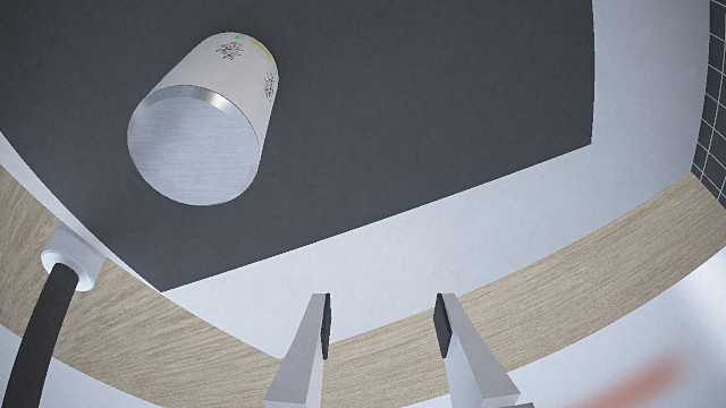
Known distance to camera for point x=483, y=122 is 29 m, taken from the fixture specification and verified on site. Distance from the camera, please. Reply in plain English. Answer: I think there's been a mix-up: it looks like 29.1 cm, not 29 m.
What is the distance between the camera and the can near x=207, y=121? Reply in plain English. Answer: Estimated at 14.5 cm.
